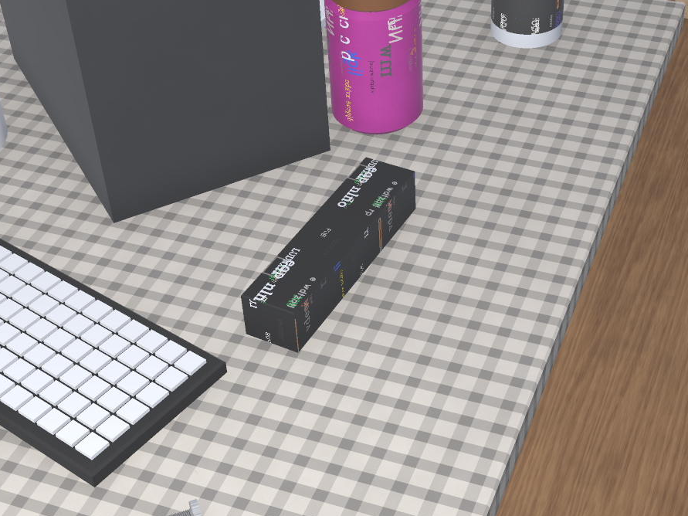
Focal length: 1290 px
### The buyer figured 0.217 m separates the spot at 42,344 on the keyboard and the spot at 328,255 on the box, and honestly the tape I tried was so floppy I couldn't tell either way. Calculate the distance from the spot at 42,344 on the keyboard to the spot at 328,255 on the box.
Around 0.218 m.

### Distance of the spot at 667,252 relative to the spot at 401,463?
Approximately 1.485 m.

